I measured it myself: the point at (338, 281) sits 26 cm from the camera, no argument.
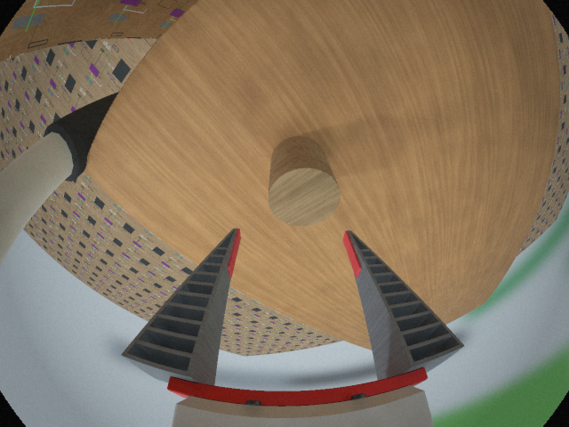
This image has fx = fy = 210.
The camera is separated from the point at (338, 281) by 26 cm.
